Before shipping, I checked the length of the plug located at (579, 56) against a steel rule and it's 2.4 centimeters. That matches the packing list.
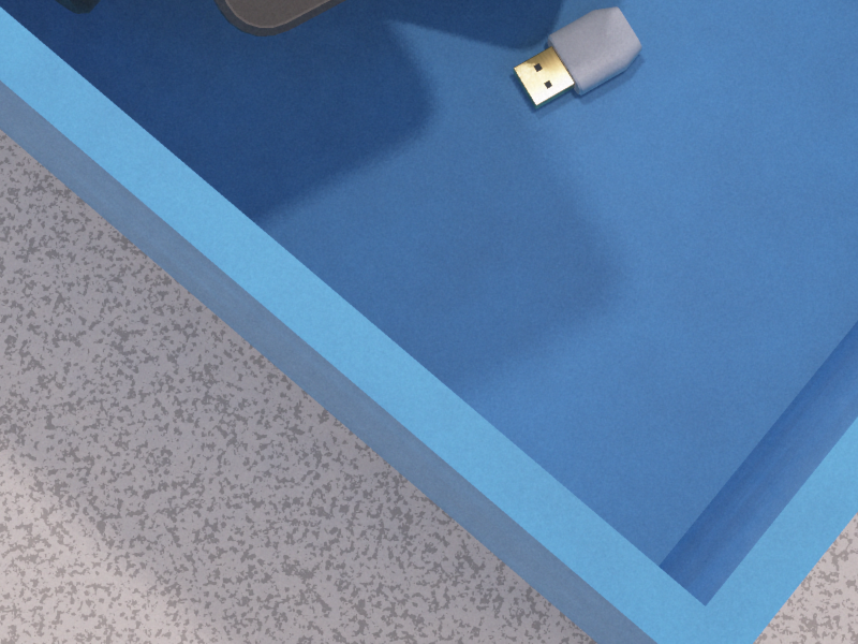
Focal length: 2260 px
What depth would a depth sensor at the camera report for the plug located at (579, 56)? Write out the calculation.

Real size ≈ 2.4 cm (from the question)
Edge pixels: (524, 89), (630, 27)
Size in pixels = √((630 - 524)² + (89 - 27)²) = 123 px
Distance = focal length · real size / size in pixels = 2260 · 2.4 / 123 = 44.1 cm
